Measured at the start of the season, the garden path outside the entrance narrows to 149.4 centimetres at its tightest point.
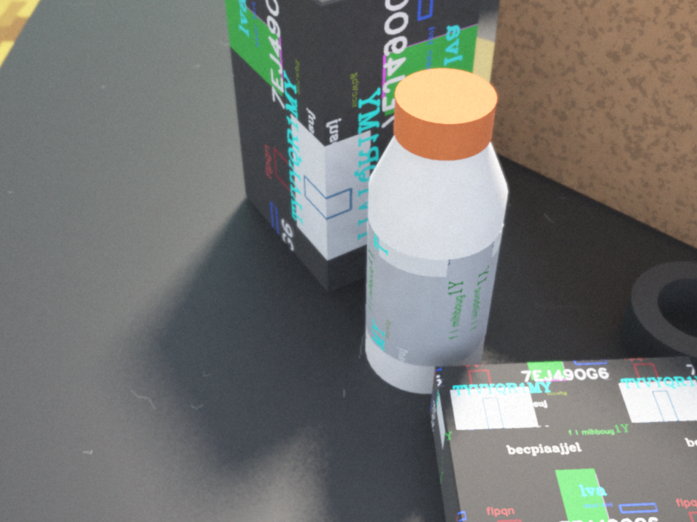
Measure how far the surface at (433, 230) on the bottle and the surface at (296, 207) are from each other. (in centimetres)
About 9.9 centimetres.
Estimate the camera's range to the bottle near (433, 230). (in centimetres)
About 26.4 centimetres.
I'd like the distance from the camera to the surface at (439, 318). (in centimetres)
About 29 centimetres.
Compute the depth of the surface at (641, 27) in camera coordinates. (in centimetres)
About 33.7 centimetres.
